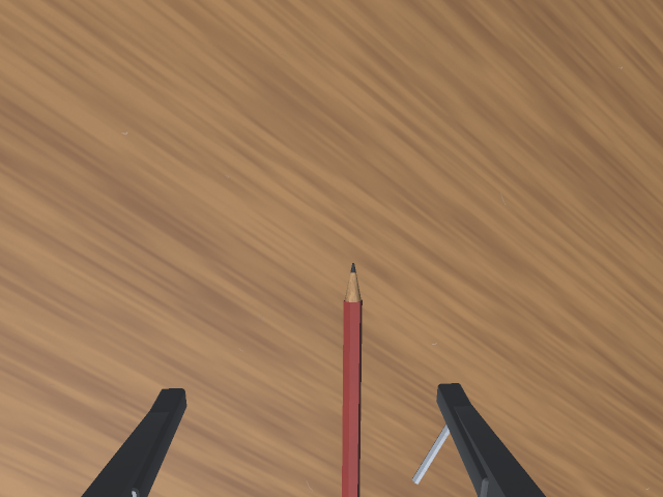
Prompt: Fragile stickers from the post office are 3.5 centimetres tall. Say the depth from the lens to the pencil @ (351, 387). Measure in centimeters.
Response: 21.2 centimetres

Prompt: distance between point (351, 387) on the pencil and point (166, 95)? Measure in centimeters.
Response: 16.2 centimetres

